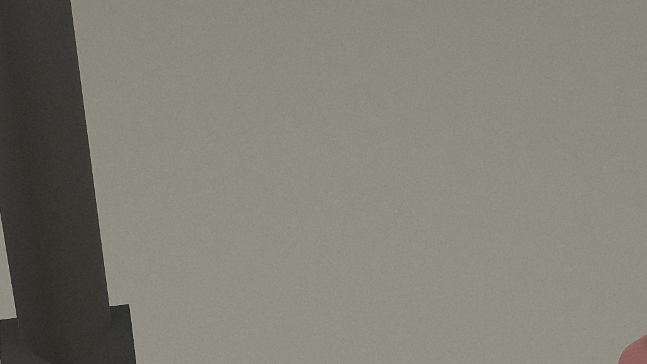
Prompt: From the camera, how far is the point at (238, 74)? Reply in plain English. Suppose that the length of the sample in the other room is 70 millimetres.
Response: The point at (238, 74) is at a depth of 2635 millimetres.

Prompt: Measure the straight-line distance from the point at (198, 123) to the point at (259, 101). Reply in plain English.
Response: Going straight from the point at (198, 123) to the point at (259, 101) covers 101 millimetres.

